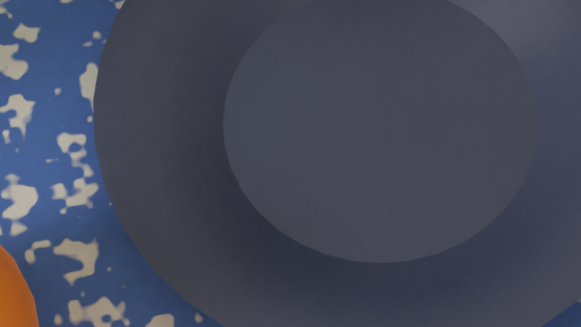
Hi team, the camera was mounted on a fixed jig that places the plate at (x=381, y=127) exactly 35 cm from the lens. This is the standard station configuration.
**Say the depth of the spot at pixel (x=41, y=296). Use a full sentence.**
The depth of the spot at pixel (x=41, y=296) is 33.9 cm.

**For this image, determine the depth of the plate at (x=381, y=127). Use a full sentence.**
The distance between the lens and the plate at (x=381, y=127) is 35 cm.

